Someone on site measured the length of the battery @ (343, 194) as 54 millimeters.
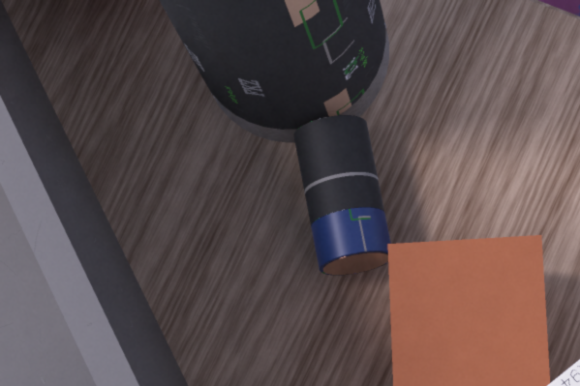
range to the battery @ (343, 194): 607 millimeters
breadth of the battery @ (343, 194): 25 millimeters
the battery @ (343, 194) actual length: 54 millimeters
